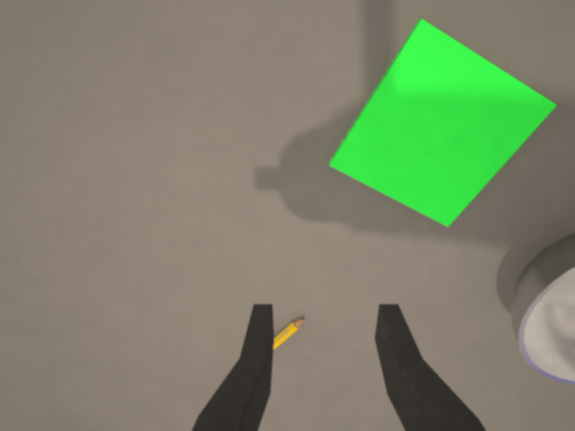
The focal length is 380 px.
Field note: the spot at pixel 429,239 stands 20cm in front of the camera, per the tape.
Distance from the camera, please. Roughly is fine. Based on your figure, 20cm.
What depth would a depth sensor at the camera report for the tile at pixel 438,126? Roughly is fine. It's 17cm away.
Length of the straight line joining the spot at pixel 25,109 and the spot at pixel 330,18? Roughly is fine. 14cm
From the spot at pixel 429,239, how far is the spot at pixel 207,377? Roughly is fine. Straight line: 18cm.
